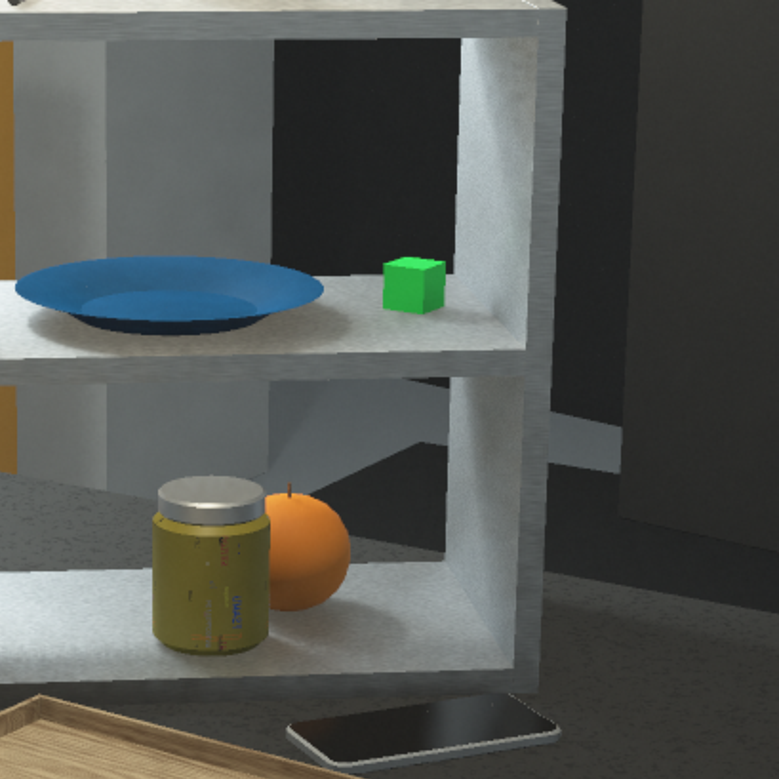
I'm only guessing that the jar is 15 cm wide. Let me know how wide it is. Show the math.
Distance from the camera ~ 183.9 cm
Edge pixels: (153, 566), (269, 566)
Apparent span = 269 - 153 = 116 px
Focal length ~ 2860 px
True span = distance from the camera * apparent span / focal length = 183.9 * 116 / 2860 = 7.5 cm
